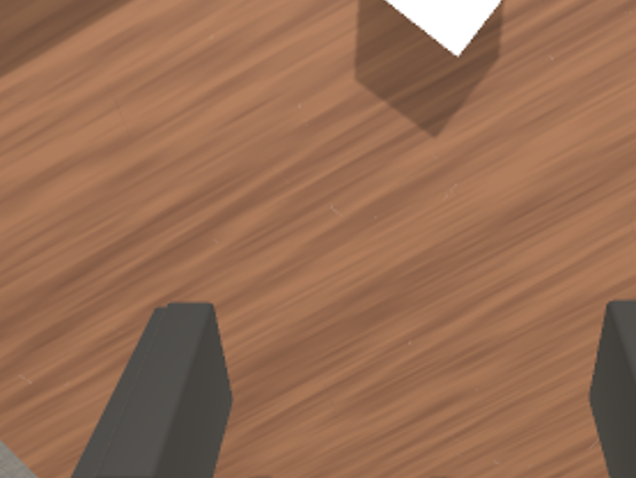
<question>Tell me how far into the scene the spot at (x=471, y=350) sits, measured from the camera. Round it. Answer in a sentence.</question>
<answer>The spot at (x=471, y=350) sits about 32 centimeters away.</answer>
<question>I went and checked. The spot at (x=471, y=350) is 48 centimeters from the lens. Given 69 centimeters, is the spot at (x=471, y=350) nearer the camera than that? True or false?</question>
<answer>true</answer>
